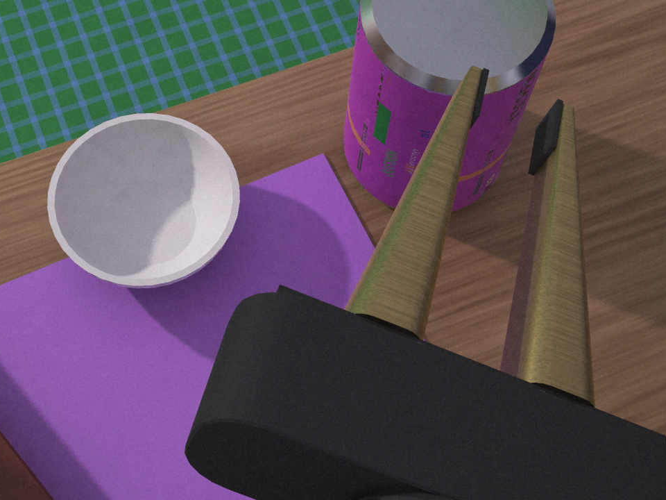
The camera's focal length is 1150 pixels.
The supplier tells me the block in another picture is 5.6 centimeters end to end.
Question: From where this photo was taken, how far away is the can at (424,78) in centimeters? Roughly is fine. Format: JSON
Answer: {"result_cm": 42}

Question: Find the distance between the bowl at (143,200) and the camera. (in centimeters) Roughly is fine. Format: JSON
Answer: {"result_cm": 51}

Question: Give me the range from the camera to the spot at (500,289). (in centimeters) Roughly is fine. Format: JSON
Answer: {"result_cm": 51}

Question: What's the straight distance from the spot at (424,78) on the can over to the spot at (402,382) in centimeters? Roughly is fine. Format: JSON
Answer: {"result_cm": 17}

